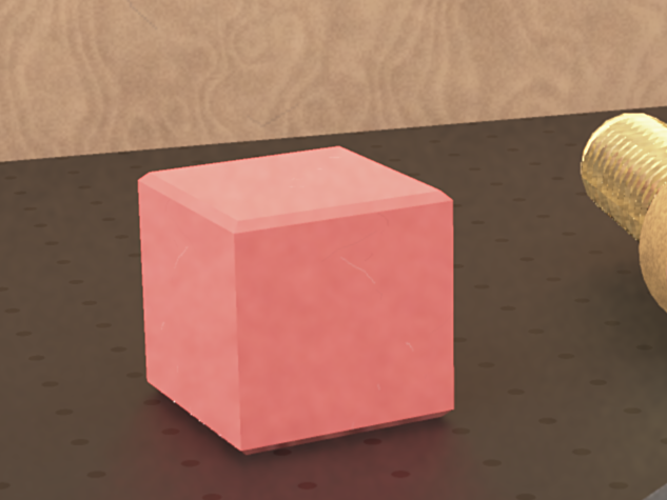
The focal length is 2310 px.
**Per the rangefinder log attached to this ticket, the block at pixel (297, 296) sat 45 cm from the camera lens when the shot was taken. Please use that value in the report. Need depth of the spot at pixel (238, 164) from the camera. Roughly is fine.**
49 cm

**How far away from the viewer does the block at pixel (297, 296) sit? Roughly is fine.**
45 cm

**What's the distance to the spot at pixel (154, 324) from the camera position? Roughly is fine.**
49 cm

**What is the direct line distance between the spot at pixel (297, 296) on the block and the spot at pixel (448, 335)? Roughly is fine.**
4 cm

